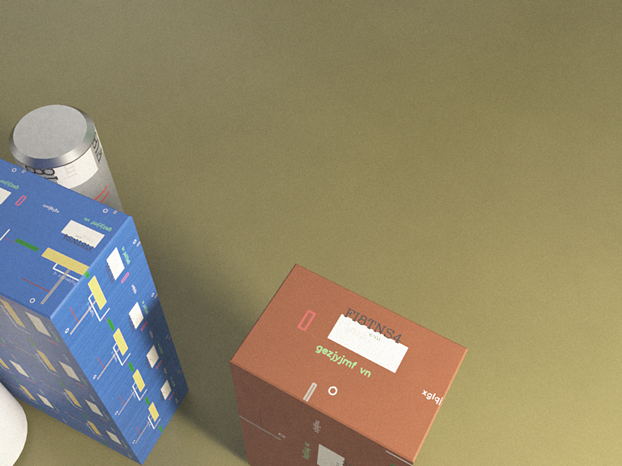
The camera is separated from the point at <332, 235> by 56.5 centimetres.
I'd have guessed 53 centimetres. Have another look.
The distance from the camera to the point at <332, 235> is 56.5 centimetres.
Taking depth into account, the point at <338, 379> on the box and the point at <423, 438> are 4.5 centimetres apart.
